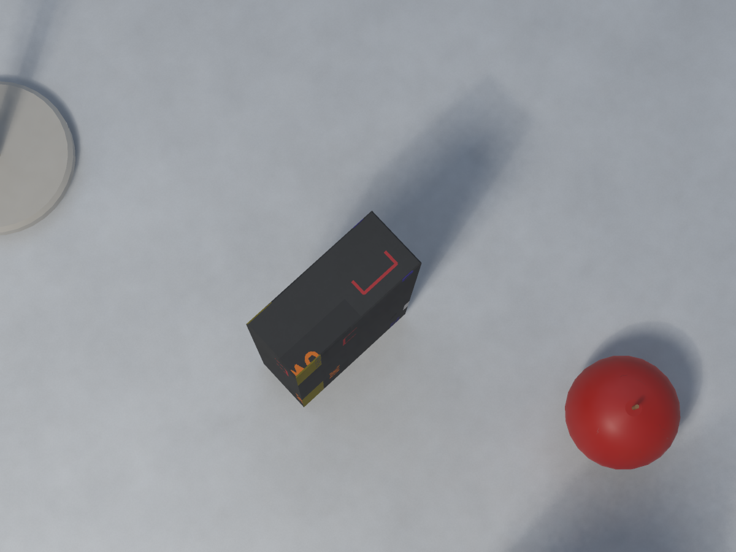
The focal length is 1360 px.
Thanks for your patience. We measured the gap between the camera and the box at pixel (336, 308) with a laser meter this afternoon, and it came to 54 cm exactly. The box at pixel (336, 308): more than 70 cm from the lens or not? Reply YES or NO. NO
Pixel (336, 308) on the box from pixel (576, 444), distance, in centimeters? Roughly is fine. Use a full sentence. As the crow flies, pixel (336, 308) on the box to pixel (576, 444) is 17 cm.
